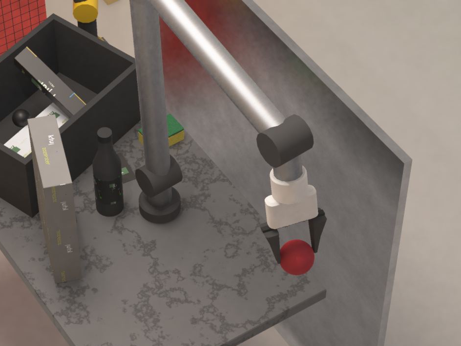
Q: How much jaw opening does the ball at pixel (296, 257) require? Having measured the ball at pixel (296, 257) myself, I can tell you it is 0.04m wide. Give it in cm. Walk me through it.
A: Physical span = 4.0 cm (your figure)
There's nothing to calculate: the width is 4.0 cm.
